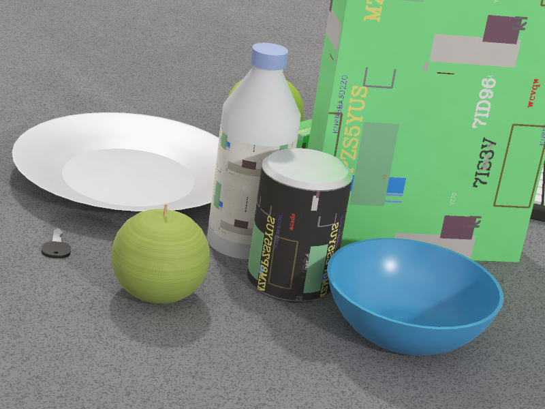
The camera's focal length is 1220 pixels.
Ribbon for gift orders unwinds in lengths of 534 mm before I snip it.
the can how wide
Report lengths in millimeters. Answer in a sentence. Width-wise, the can comes in at 73 mm.
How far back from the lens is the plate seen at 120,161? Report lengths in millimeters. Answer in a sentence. Relative to the camera, the plate seen at 120,161 sits at a depth of 1196 mm.
